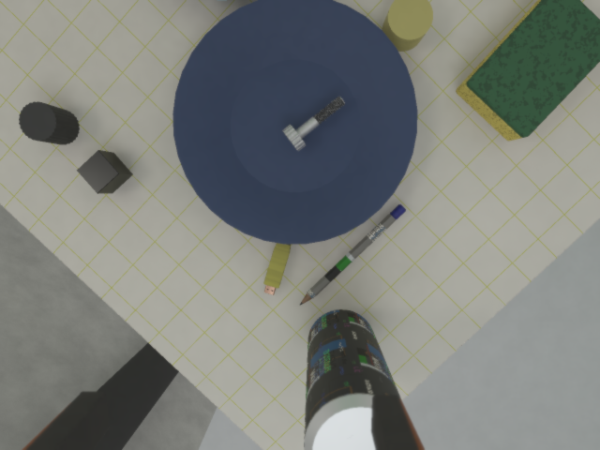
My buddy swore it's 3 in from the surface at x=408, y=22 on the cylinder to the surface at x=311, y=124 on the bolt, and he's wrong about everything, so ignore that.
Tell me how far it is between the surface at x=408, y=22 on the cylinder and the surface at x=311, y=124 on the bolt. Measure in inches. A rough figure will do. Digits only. 4
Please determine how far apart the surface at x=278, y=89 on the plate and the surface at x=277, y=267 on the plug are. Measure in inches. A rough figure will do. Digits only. 5
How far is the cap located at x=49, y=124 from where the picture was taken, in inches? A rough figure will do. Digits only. 11
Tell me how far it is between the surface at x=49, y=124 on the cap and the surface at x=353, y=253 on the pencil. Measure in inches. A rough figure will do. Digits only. 9
